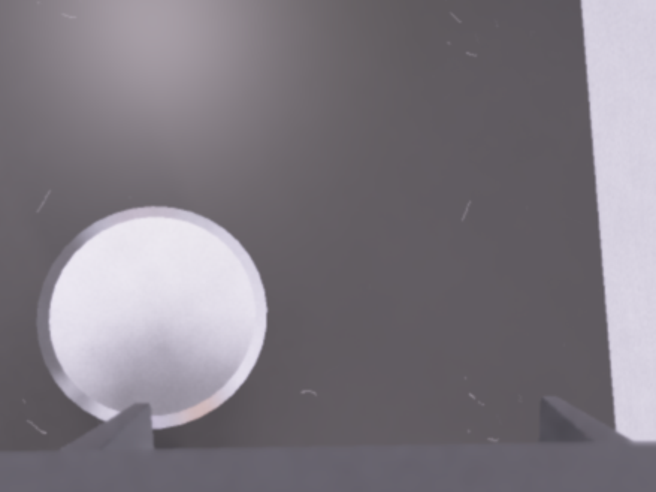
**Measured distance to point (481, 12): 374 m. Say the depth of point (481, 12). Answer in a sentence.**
374 m can't be right. It looks like about 374 millimetres.

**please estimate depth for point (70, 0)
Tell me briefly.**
Estimated at 318 millimetres.

